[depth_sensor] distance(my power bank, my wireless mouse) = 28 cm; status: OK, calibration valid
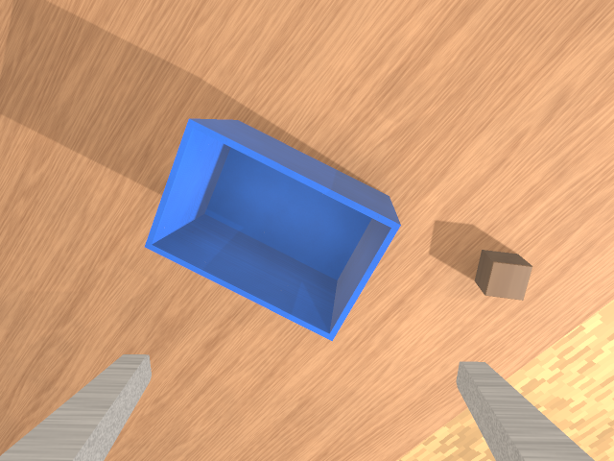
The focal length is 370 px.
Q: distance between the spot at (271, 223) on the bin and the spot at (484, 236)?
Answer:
16 cm
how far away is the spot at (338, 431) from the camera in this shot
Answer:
34 cm
